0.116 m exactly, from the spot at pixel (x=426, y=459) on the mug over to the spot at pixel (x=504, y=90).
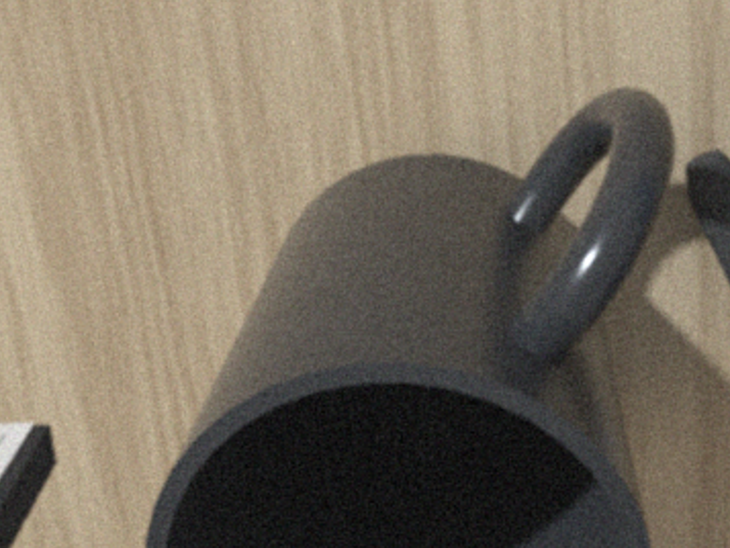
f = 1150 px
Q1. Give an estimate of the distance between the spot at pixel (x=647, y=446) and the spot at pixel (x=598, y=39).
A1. 0.129 m

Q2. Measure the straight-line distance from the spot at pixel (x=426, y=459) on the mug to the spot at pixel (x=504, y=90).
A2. 0.116 m

